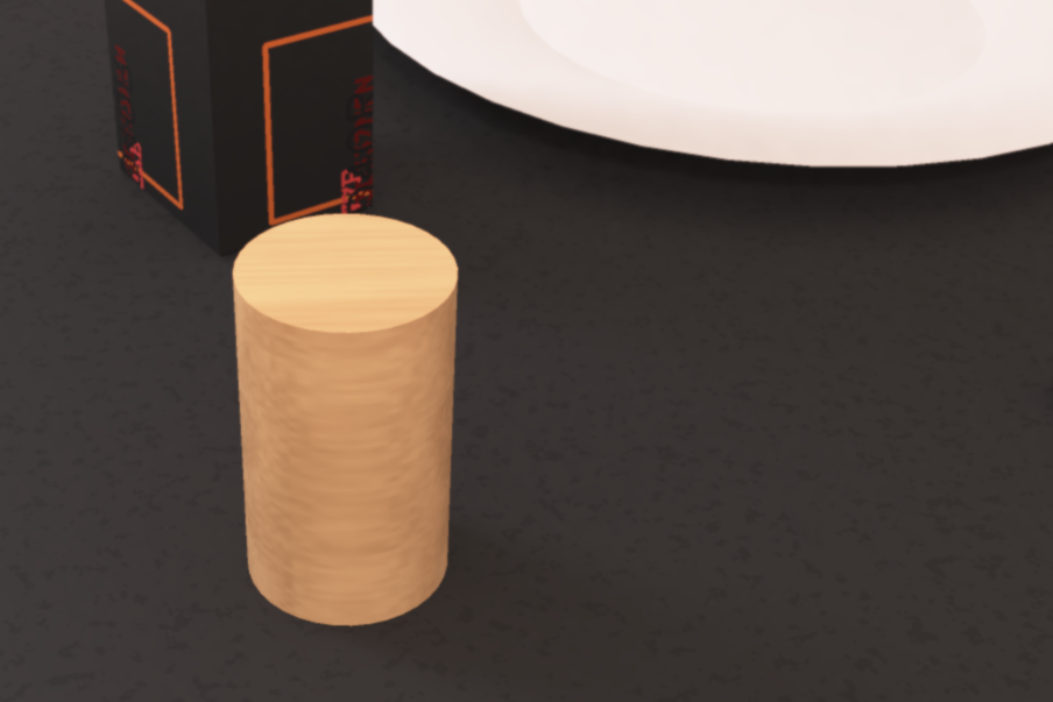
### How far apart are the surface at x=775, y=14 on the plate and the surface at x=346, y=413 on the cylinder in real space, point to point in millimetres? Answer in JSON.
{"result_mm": 263}

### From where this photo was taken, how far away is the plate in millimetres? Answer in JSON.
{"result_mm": 478}

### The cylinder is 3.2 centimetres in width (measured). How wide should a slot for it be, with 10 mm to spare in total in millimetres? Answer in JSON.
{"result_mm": 42}

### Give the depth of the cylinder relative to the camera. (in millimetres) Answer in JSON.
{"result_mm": 259}

